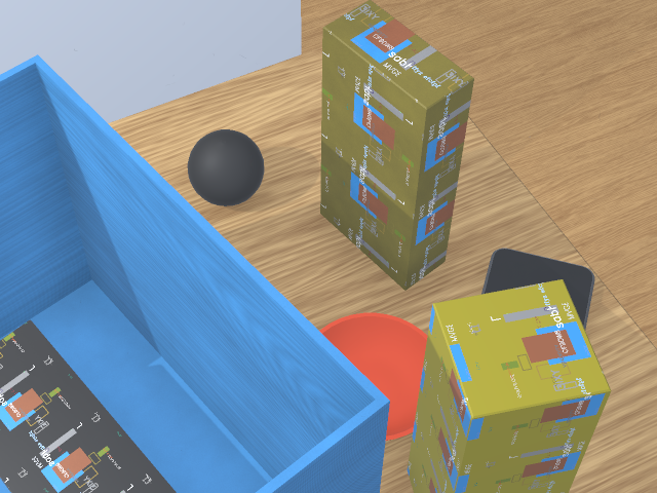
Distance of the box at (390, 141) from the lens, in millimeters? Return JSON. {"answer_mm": 735}
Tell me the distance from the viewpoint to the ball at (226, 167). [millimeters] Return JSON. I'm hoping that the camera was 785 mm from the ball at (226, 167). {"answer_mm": 836}
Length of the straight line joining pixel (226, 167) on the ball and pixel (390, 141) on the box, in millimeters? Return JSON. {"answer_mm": 153}
